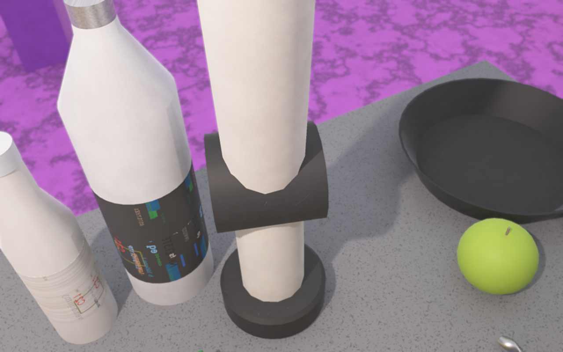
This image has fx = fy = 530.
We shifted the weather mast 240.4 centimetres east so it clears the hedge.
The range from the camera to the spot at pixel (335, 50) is 251.6 centimetres.
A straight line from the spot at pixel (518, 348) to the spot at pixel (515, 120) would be 33.9 centimetres long.
